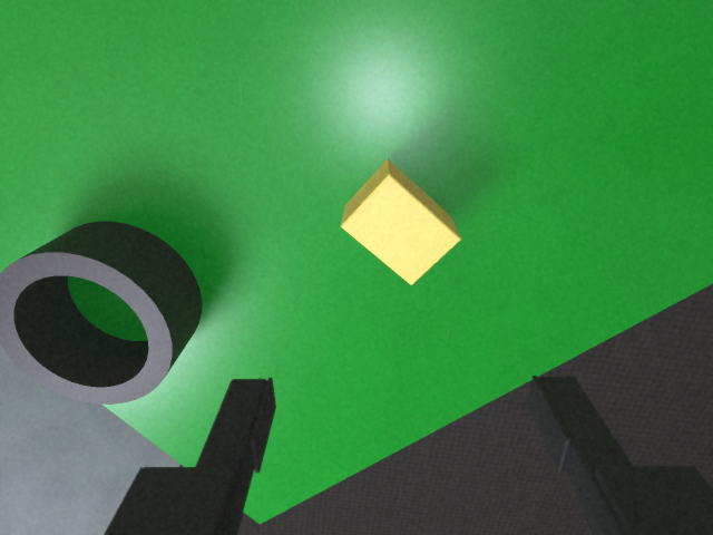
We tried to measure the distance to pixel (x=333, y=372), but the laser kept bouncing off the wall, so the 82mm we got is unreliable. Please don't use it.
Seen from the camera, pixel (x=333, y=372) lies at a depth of 315mm.
